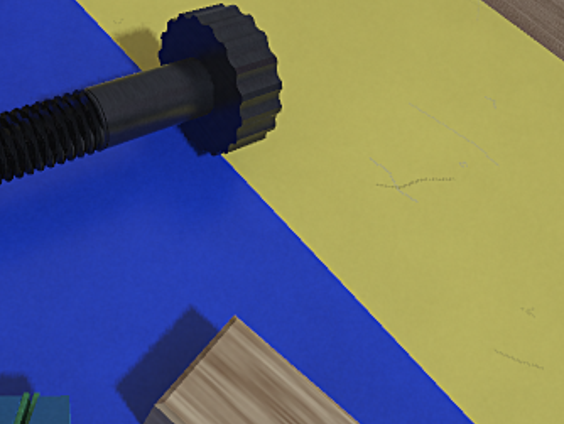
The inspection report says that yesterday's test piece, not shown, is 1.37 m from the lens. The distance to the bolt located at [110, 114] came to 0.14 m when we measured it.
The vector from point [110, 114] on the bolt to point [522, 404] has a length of 0.11 m.
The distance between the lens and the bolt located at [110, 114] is 0.14 m.
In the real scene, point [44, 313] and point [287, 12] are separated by 0.12 m, point to point.
